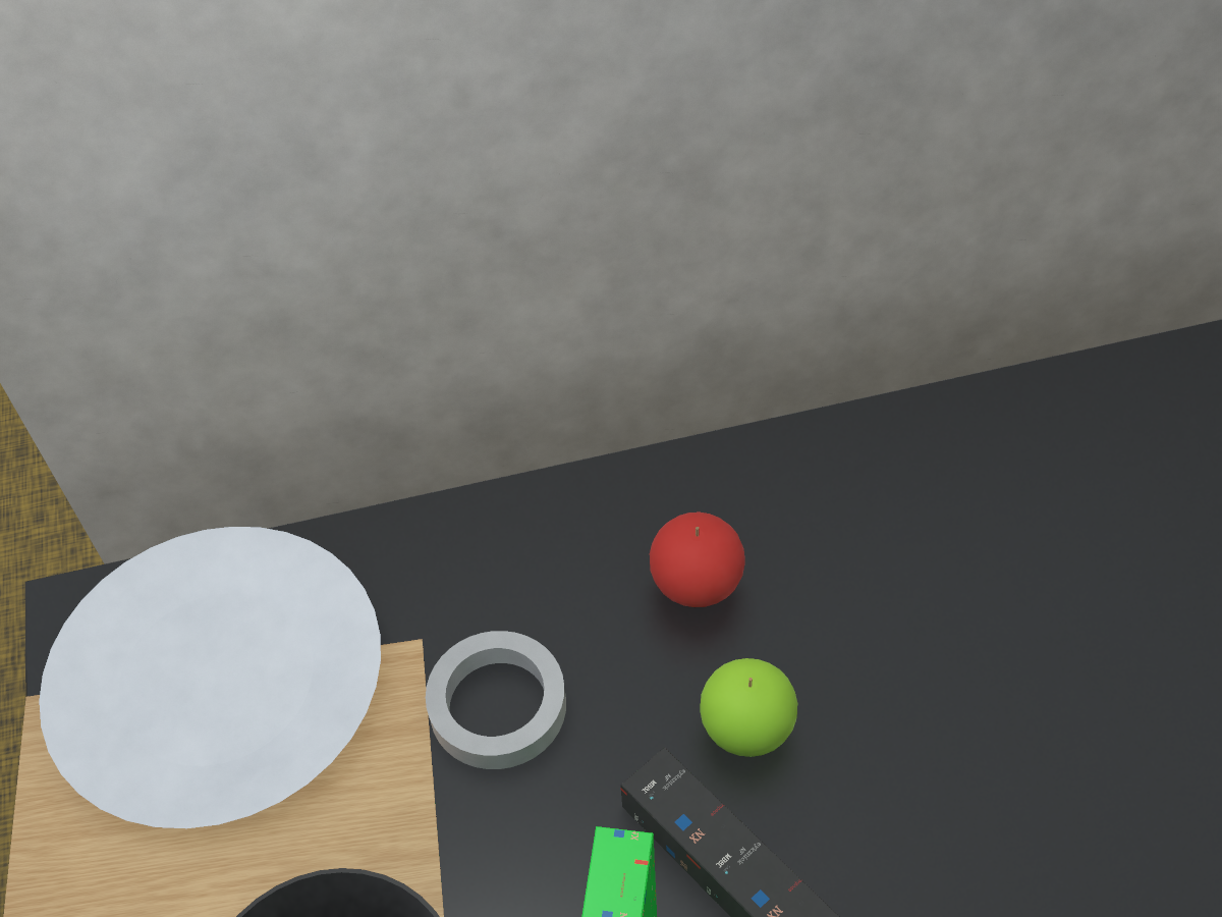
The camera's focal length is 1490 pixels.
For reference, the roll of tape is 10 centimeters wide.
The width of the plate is 25.2 centimeters.
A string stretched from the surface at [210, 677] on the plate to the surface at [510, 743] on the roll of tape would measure 24.2 centimeters.
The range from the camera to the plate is 112.5 centimeters.
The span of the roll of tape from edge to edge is 10 centimeters.
